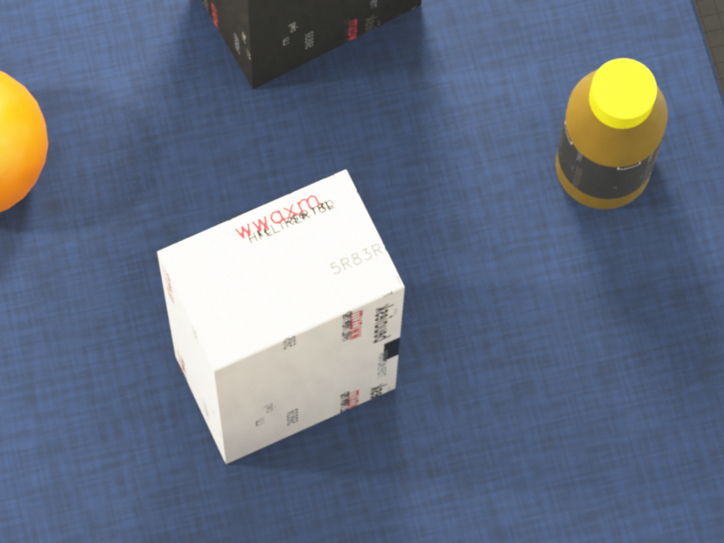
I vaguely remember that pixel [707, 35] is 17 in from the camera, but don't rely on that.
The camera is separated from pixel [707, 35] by 88.2 in.
